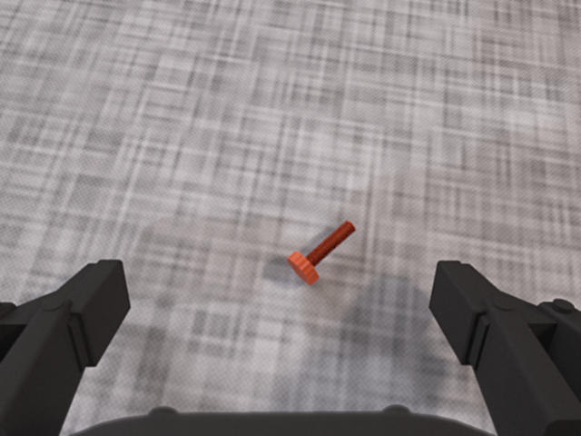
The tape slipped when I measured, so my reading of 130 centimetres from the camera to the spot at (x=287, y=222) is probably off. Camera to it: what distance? roughly 13.8 centimetres
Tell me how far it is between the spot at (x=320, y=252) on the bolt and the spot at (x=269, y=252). roughly 1.9 centimetres
